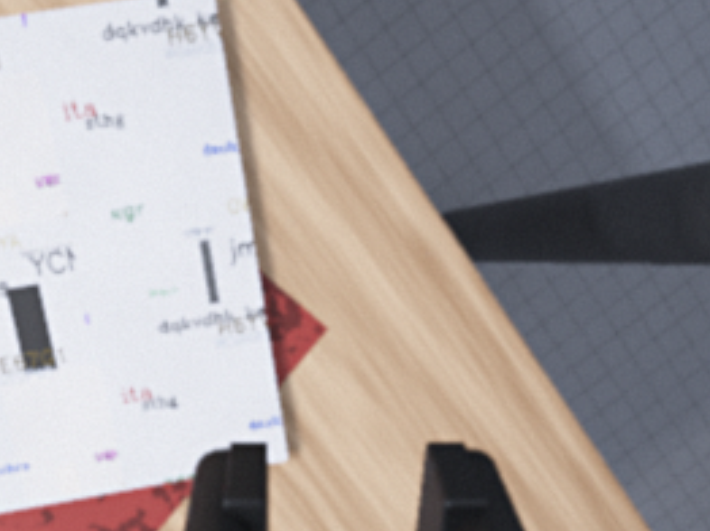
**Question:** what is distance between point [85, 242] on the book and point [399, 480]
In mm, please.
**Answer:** 209mm

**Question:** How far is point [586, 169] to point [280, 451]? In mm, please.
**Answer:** 1137mm

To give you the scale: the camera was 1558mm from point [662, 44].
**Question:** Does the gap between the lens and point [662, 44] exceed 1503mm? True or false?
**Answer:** true

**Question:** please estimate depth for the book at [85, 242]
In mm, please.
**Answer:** 385mm

